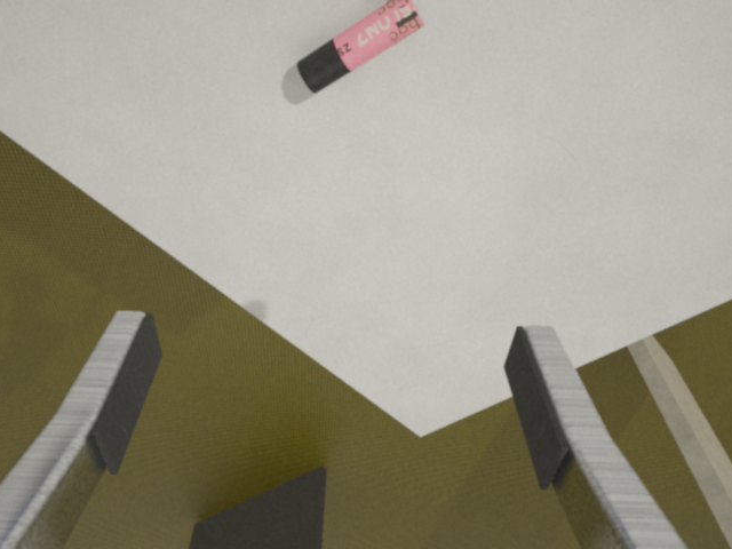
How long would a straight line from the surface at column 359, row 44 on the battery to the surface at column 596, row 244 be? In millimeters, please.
About 160 millimetres
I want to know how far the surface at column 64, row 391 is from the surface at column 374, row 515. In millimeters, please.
About 1474 millimetres
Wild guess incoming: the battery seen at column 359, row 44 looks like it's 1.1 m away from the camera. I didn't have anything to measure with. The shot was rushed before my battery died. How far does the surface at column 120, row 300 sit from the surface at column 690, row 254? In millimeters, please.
About 1606 millimetres
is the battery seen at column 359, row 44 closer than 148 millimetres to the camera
No
